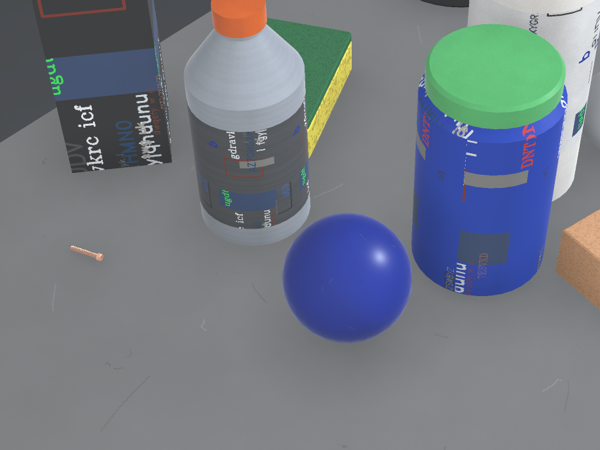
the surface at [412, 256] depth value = 0.747 m
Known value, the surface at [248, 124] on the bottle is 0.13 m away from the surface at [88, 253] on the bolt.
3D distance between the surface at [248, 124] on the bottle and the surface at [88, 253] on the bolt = 0.13 m
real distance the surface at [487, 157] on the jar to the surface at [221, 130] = 0.14 m
